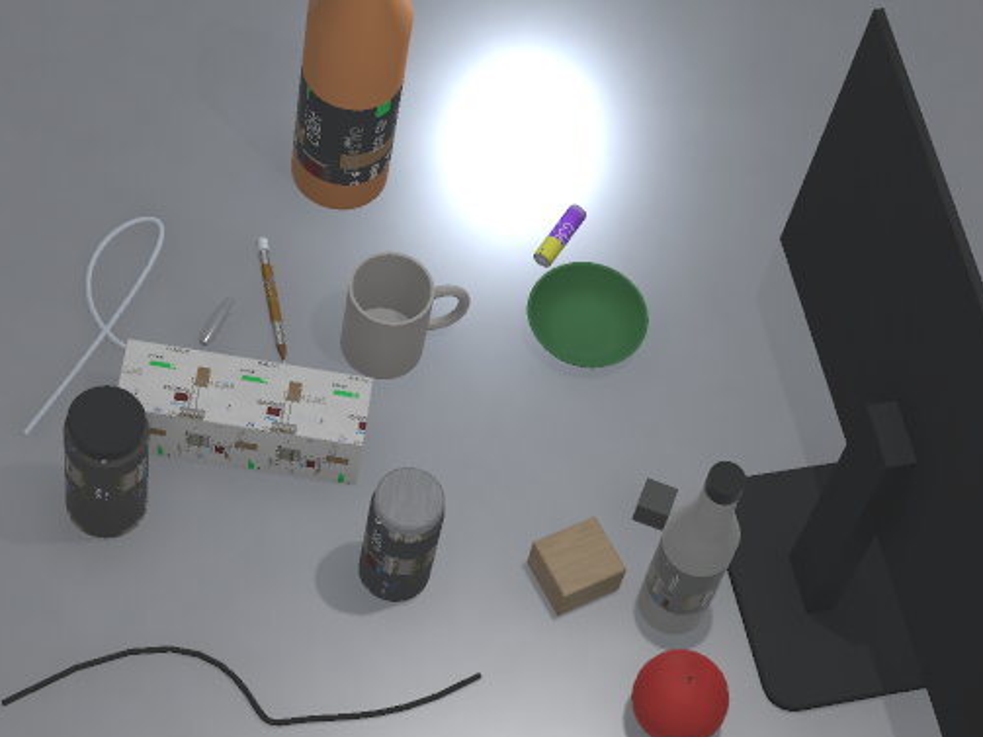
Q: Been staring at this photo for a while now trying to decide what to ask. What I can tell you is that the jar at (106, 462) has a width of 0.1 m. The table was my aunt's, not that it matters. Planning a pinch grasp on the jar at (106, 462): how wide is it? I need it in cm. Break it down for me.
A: True span ≈ 10.0 cm (from the question)
Answer: 10.0 cm
